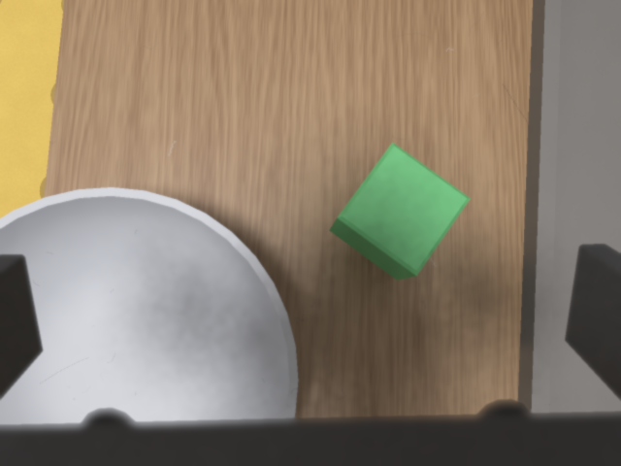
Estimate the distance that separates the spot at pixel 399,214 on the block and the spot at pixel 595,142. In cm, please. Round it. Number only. 11
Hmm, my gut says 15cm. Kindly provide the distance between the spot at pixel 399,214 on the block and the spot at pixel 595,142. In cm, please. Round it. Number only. 11
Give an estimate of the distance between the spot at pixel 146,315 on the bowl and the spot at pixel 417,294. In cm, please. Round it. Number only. 11
